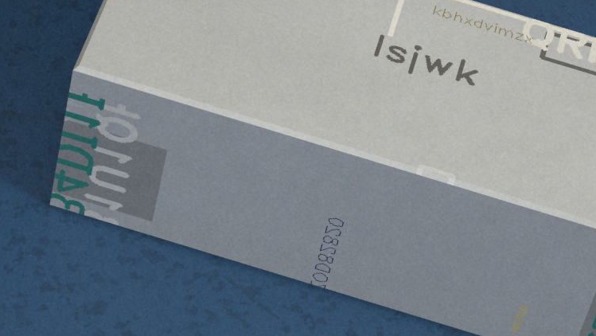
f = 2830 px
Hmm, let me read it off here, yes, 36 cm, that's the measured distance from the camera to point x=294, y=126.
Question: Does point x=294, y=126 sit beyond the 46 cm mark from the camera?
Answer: No.

